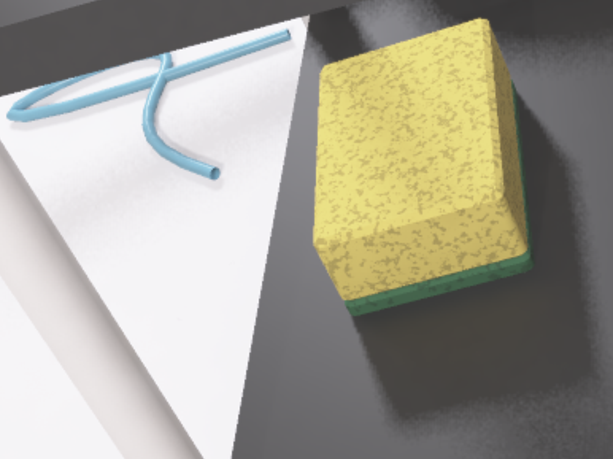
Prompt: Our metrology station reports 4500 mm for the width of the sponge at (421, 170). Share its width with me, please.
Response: Roughly 69 mm. The 4500 mm figure must have the wrong number or unit.

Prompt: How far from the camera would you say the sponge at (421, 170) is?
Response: Its depth is about 532 mm.

